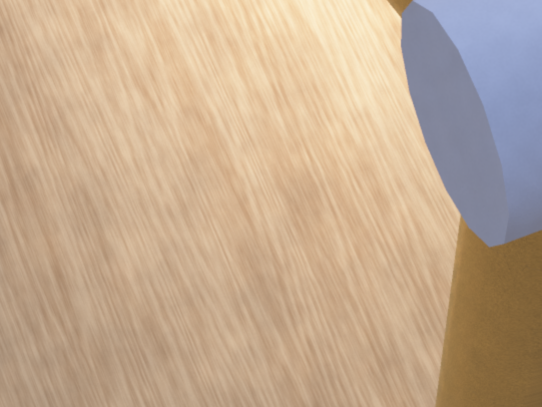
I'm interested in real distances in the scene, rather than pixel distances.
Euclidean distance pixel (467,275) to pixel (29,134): 68.2 centimetres
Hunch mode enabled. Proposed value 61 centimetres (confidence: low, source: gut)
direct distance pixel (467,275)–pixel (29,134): 68.2 centimetres
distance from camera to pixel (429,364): 109.6 centimetres
